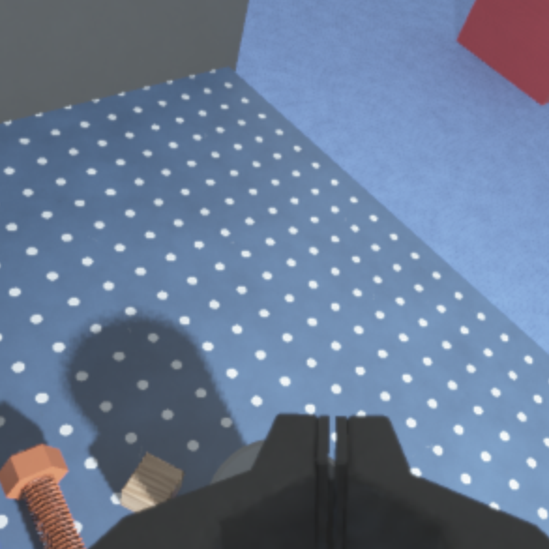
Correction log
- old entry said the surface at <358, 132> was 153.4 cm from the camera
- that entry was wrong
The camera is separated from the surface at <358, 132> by 236.6 cm.
